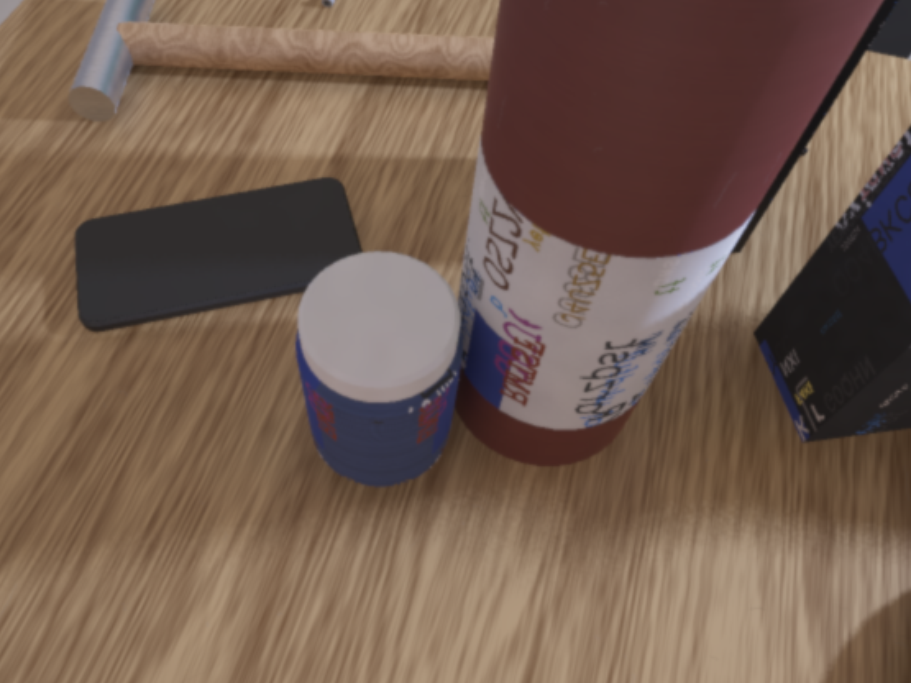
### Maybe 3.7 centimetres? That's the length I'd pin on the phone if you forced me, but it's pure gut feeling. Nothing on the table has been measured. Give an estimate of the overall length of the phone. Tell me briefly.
About 14.4 centimetres.

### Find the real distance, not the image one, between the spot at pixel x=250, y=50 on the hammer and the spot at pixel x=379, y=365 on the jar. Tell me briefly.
Roughly 28.2 centimetres.

